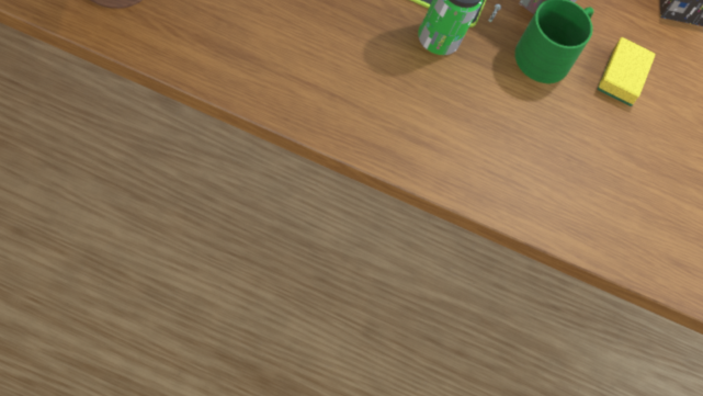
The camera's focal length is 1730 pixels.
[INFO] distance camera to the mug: 250 centimetres
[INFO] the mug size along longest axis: 12 centimetres
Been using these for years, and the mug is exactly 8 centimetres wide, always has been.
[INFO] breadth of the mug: 8 centimetres
